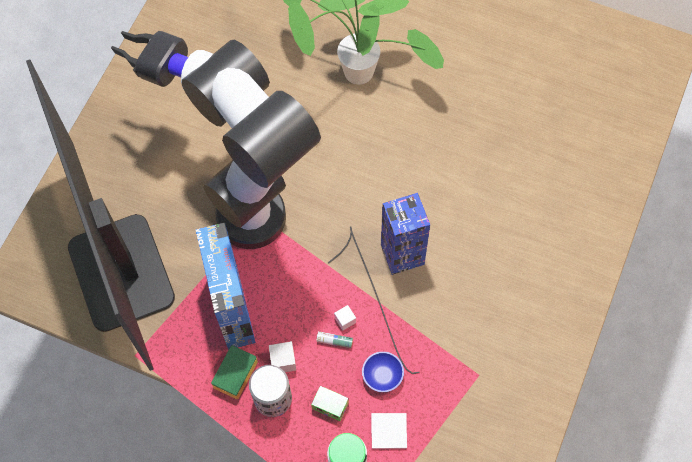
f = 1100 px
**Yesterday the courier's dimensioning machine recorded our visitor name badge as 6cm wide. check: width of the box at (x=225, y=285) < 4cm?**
No.

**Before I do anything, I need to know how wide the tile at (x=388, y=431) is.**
6cm.

